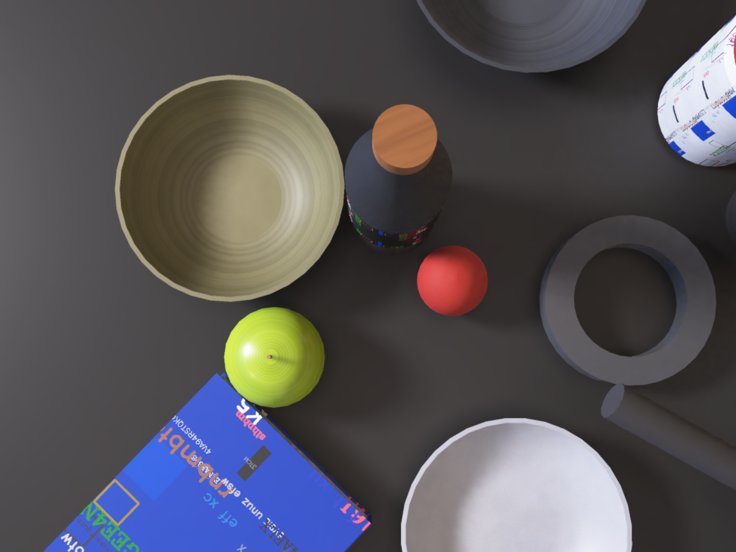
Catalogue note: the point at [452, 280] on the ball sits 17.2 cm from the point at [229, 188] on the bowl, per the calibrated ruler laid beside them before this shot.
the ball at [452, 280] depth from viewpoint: 63.8 cm
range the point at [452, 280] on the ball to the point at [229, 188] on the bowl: 17.2 cm
